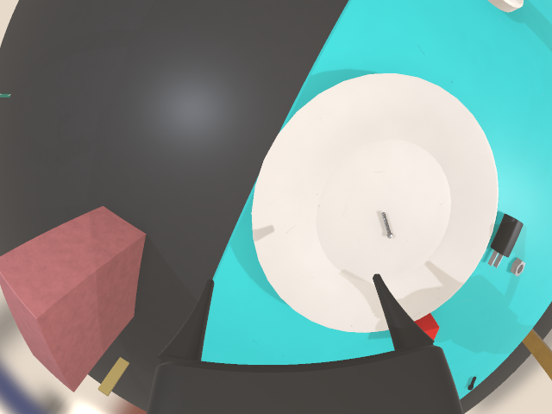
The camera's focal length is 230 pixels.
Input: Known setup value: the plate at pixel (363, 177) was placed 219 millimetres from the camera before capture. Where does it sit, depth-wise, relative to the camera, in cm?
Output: 21.9
